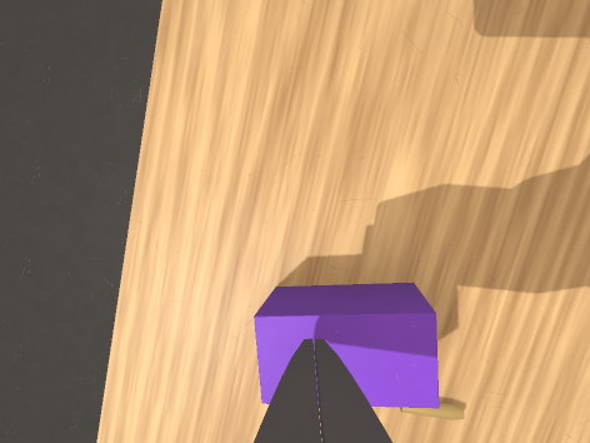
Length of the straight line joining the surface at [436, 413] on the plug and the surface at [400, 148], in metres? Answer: approximately 0.155 m
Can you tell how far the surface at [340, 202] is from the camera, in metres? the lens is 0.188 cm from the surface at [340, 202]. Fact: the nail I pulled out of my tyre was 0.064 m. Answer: I think there's been a mix-up: it looks like 0.188 m, not 0.188 cm.
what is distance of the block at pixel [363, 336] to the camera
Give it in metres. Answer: approximately 0.144 m
